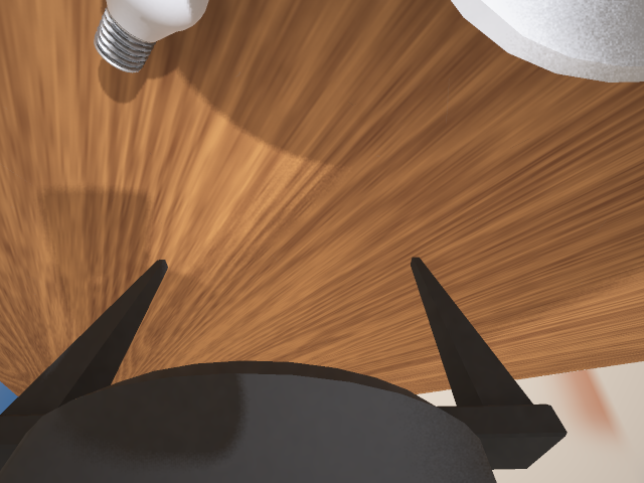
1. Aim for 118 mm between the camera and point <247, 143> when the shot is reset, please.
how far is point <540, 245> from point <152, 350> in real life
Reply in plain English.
498 mm
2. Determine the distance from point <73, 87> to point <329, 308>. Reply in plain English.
My estimate is 252 mm.
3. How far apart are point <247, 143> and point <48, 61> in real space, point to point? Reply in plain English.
My estimate is 75 mm.
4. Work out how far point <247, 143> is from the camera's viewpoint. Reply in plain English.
Roughly 141 mm from the viewpoint.
